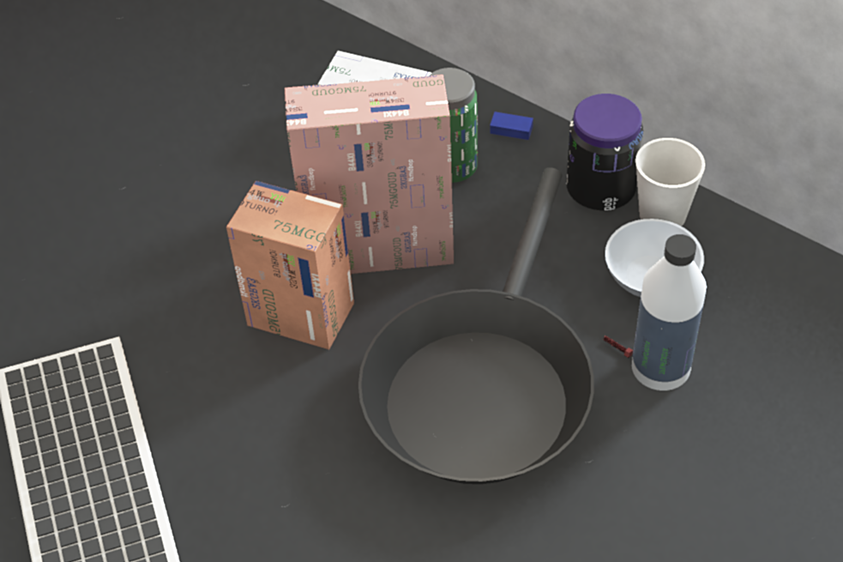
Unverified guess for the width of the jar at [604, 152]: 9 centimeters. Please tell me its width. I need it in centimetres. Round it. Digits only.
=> 8
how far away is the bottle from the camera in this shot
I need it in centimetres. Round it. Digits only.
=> 140
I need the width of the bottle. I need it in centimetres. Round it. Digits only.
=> 6
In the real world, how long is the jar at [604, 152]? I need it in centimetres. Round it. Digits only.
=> 13
